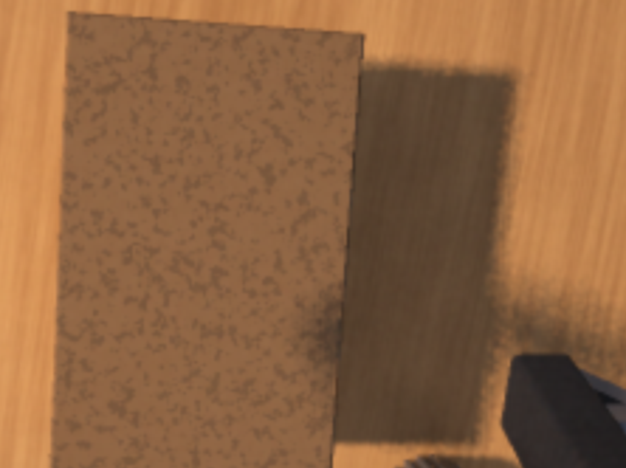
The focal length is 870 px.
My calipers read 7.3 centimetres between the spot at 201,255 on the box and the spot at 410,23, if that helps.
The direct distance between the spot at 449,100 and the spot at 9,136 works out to 9 centimetres.
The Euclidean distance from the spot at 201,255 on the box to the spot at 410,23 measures 7.3 centimetres.
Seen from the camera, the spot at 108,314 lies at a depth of 13.8 centimetres.
